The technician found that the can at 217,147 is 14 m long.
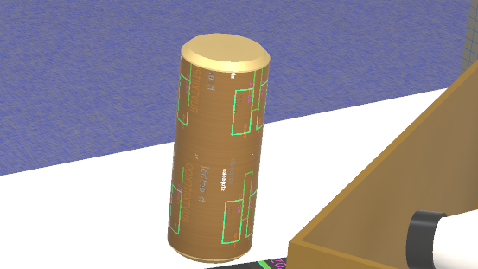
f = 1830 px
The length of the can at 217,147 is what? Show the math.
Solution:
14 m can't be right, so I'll go by the picture.
Distance from the camera ≈ 111.0 cm
Endpoints: (209, 263), (226, 34)
Size in the image = sqrt((226 - 209)^2 + (263 - 34)^2) = 230 px
Actual size = distance from the camera * size in the image / focal length = 111.0 * 230 / 1830 = 14.0 cm
